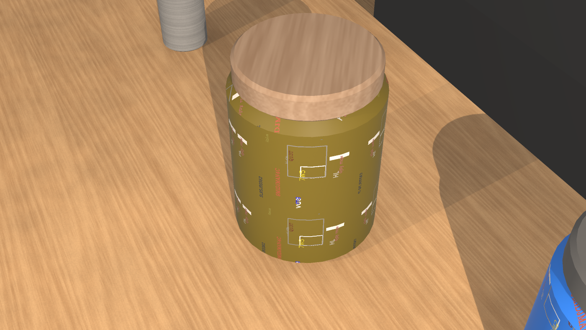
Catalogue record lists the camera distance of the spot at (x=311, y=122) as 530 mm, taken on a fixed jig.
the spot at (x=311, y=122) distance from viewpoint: 530 mm.
